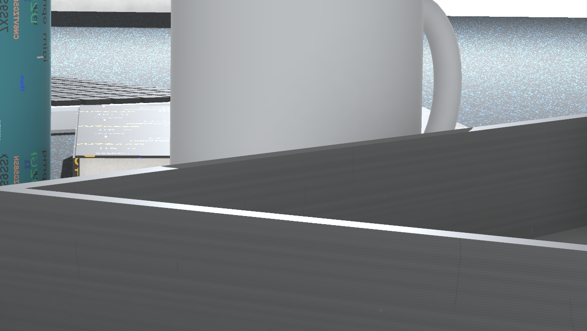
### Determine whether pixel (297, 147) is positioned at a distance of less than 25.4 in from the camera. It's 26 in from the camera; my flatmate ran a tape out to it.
no

